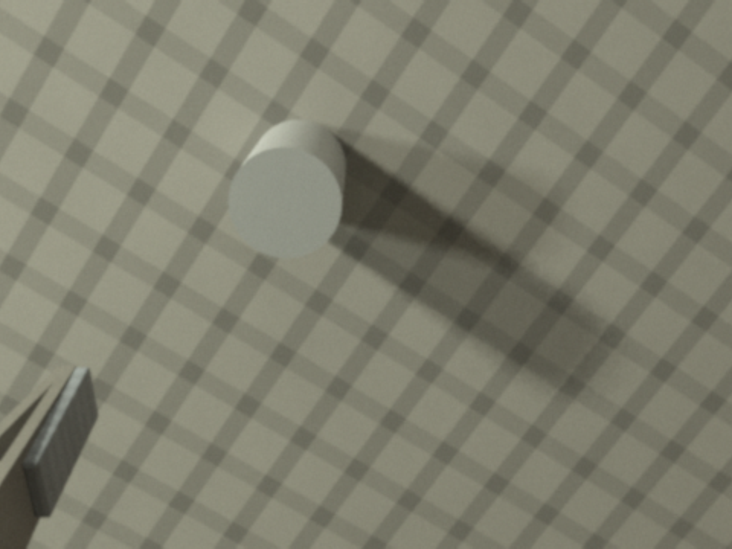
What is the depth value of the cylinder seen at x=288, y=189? approximately 243 millimeters
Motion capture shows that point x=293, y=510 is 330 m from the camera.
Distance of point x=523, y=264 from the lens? approximately 307 millimeters
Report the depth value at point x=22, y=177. approximately 298 millimeters
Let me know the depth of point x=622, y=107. approximately 292 millimeters
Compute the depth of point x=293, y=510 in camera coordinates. It looks closer to 333 millimeters, so I'd double-check that 330 m.
